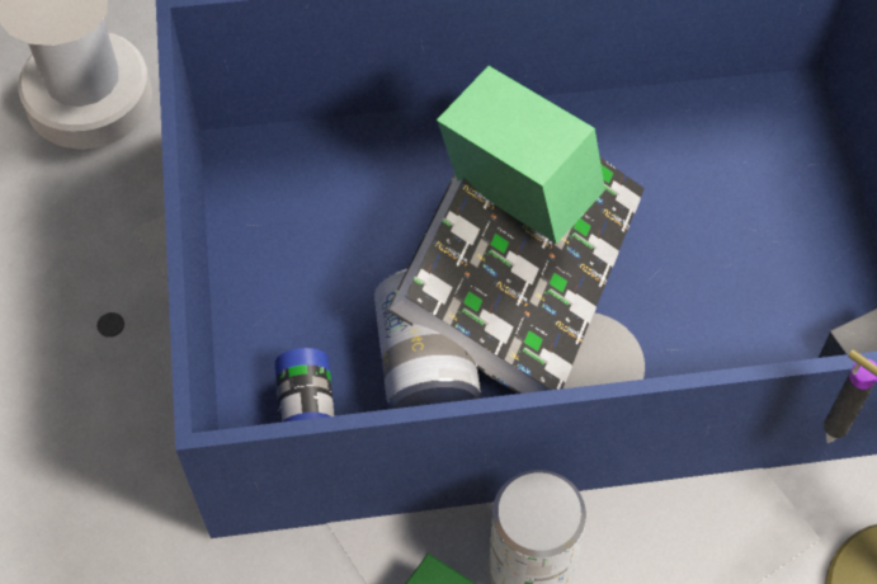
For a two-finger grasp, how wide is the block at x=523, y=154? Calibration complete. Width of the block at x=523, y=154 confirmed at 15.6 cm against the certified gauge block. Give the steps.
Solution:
Physical size = 15.6 cm (from the question)
There's nothing to calculate: the width is 15.6 cm.
